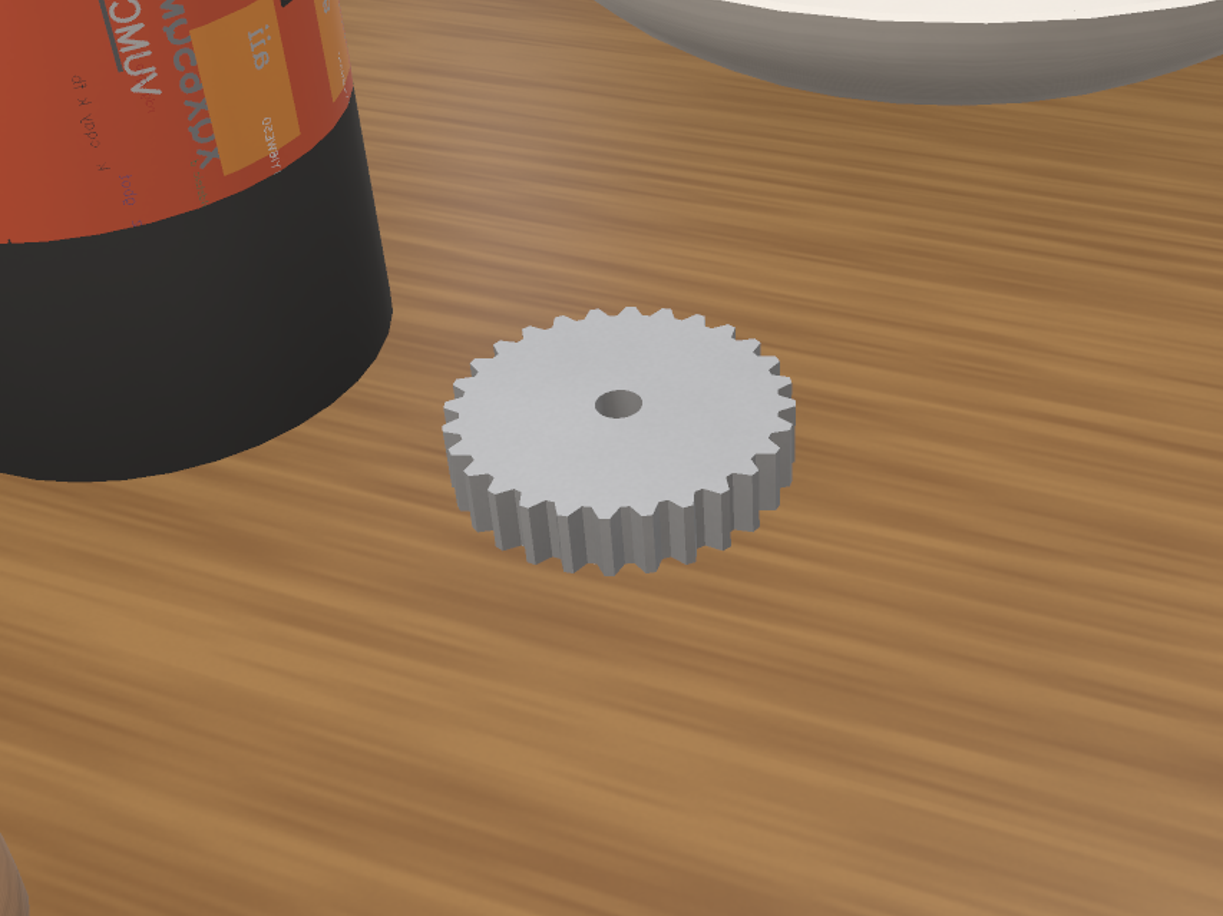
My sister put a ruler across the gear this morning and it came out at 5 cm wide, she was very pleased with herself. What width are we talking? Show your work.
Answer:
Physical size = 5.0 cm (given)
No estimate is needed, so the answer is 5.0 cm.
